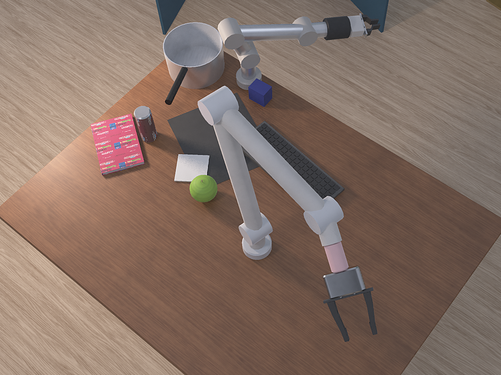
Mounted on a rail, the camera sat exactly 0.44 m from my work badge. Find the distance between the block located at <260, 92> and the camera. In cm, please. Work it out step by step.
Actual span ≈ 8.5 cm
Edge pixels: (249, 86), (271, 98)
Apparent span = √((271 - 249)² + (98 - 86)²) = 25 px
Focal length ≈ 680 px
Distance = focal length × actual span / apparent span = 680 × 8.5 / 25 = 231.2 cm
